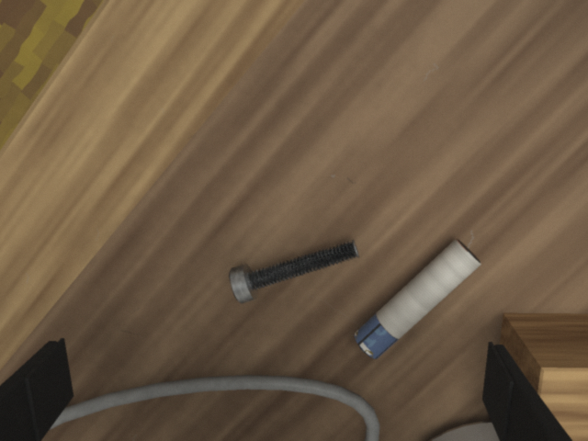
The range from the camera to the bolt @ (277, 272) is 16 cm.
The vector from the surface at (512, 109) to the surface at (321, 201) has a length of 6.1 cm.
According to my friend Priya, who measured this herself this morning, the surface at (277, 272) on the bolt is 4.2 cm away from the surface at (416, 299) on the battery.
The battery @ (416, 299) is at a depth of 15.8 cm.
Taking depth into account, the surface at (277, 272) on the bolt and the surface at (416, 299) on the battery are 4.2 cm apart.
